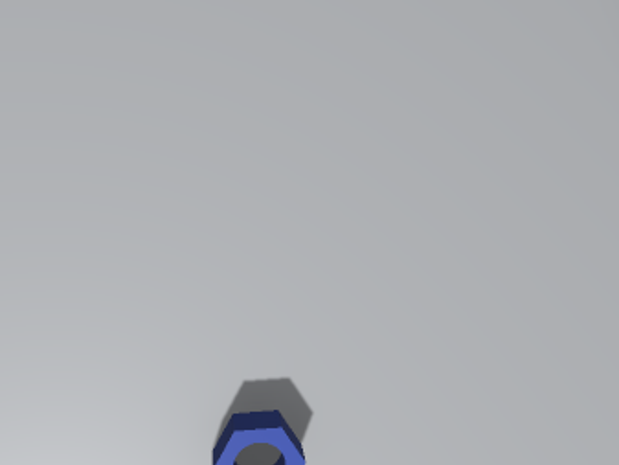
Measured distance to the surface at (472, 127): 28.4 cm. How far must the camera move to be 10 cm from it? 18.4 cm.
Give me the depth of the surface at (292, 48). Roughly 27.2 cm.
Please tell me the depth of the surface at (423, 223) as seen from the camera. Roughly 28.9 cm.
